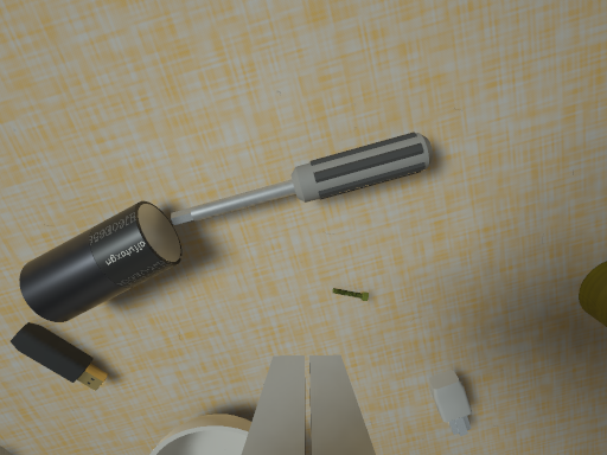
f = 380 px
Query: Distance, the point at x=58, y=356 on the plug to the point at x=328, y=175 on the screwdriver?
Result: 169 mm
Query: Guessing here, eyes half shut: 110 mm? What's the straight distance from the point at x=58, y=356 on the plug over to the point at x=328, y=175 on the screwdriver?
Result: Somewhere around 169 mm.
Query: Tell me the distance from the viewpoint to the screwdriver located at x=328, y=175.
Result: 167 mm, roughly.
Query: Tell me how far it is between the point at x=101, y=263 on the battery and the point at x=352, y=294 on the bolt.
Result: approx 122 mm
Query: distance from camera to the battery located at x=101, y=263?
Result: The depth is 160 mm.
